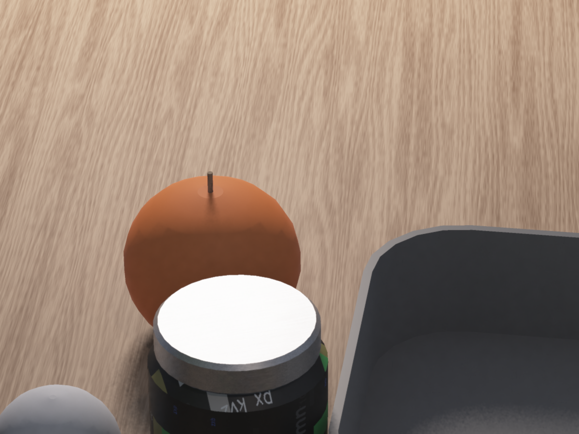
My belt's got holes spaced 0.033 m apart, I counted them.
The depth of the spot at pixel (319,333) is 0.995 m.
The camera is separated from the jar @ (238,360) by 0.974 m.
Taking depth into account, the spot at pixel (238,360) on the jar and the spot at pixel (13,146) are 0.381 m apart.
